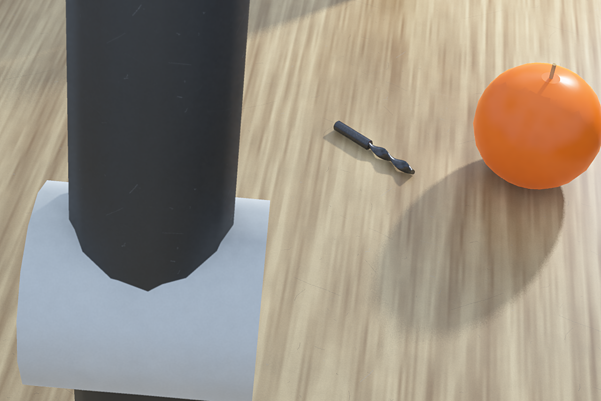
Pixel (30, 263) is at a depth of 0.45m.
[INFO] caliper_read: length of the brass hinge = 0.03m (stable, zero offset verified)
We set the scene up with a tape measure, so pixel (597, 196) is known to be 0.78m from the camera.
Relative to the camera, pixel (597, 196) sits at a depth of 0.78m.
